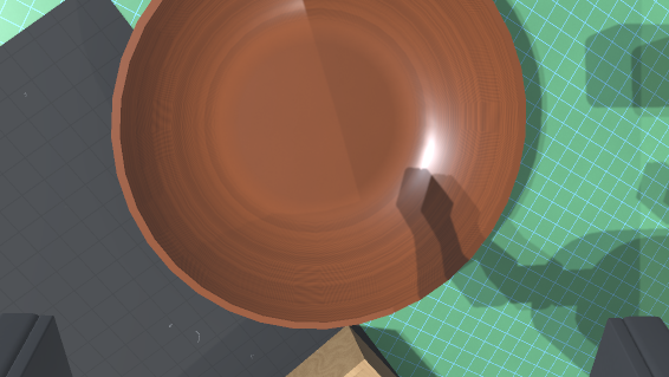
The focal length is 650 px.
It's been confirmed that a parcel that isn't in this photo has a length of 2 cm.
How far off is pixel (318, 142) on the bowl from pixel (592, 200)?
Roughly 14.5 cm
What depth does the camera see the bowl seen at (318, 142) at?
Roughly 28.6 cm
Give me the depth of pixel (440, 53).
Roughly 27.7 cm
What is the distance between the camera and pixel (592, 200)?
Roughly 32.5 cm
